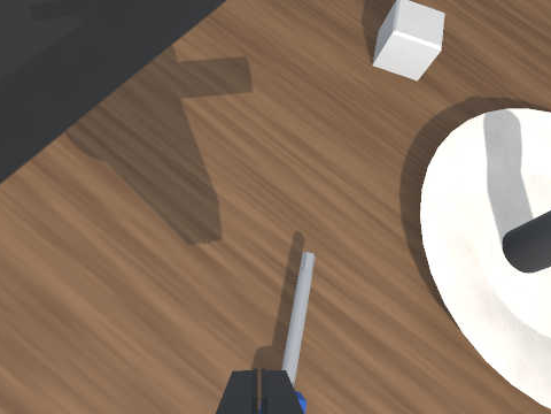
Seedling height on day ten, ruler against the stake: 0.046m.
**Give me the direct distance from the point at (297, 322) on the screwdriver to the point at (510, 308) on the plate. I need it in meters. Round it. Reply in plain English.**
Going straight from the point at (297, 322) on the screwdriver to the point at (510, 308) on the plate covers 0.12m.

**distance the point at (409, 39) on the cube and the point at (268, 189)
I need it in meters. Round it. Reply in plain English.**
The vector from the point at (409, 39) on the cube to the point at (268, 189) has a length of 0.13m.

